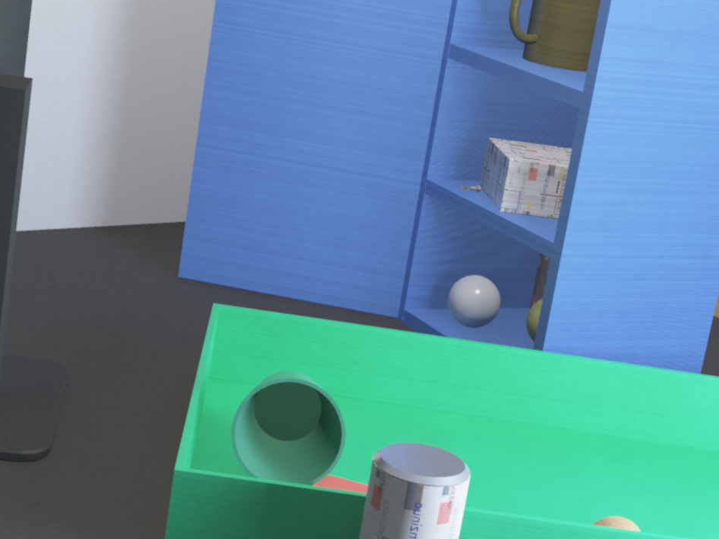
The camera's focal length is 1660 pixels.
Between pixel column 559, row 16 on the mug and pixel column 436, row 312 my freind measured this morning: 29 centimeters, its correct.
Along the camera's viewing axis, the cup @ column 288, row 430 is 112 centimeters out.
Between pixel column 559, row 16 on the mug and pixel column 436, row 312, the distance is 29 centimeters.
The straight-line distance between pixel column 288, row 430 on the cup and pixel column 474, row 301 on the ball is 35 centimeters.
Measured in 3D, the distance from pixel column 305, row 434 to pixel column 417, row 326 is 35 centimeters.
